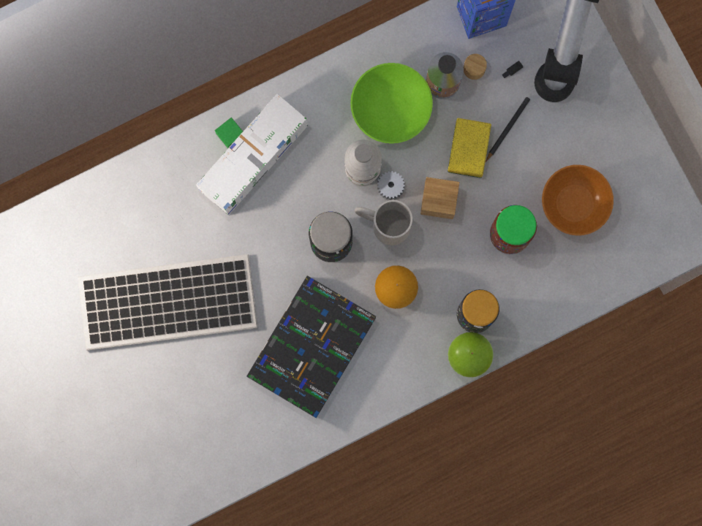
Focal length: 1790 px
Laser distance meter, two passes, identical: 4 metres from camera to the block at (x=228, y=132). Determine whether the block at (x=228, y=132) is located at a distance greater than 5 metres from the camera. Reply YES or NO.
NO
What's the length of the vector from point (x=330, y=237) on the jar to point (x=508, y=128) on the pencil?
around 0.51 metres
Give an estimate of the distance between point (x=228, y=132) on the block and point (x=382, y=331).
around 0.56 metres
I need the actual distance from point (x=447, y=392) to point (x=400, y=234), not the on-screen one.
around 0.37 metres
